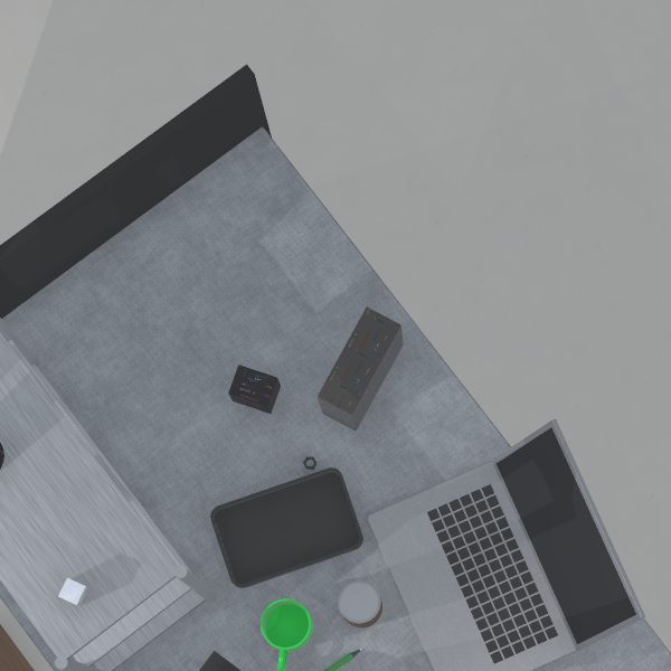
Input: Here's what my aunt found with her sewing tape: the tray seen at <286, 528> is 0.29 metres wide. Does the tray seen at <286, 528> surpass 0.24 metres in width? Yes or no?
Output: Yes.
